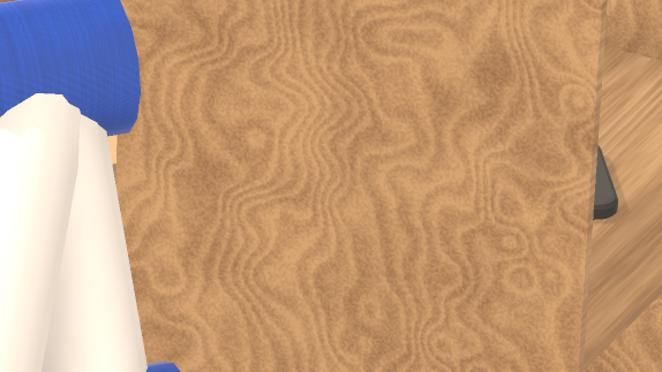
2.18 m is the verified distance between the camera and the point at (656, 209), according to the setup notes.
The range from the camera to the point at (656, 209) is 2.18 m.
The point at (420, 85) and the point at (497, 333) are 0.09 m apart.
